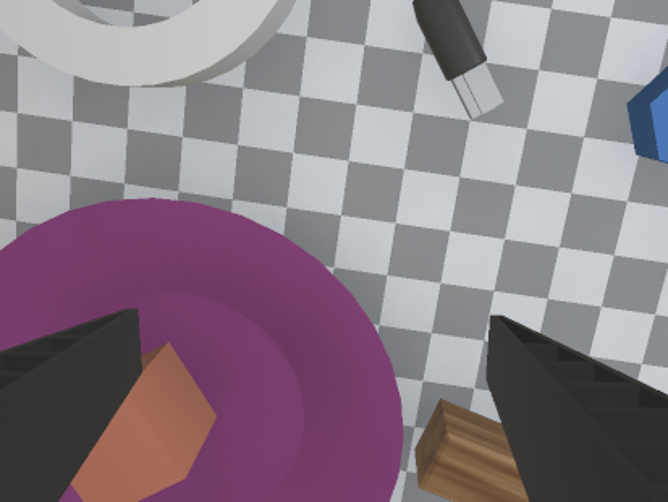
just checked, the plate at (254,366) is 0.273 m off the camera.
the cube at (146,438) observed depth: 0.235 m
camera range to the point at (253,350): 0.271 m
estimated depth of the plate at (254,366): 0.273 m
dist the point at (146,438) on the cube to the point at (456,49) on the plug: 0.205 m
